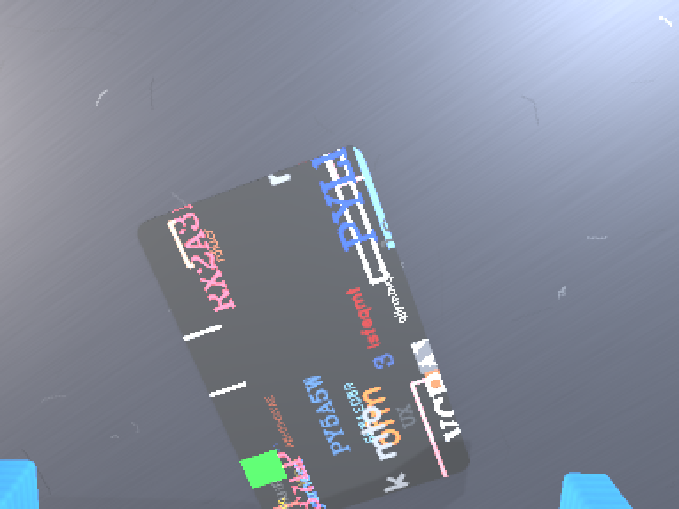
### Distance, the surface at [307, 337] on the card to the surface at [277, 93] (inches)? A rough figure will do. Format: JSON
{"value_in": 2}

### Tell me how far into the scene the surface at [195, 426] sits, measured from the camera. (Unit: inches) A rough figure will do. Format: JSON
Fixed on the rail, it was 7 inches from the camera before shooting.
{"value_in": 7}

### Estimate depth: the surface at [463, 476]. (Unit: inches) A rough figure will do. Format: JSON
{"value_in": 7}

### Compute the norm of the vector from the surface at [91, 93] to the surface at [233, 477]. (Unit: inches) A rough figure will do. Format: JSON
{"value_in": 4}

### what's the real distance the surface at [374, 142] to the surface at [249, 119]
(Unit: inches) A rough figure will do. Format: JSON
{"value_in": 1}

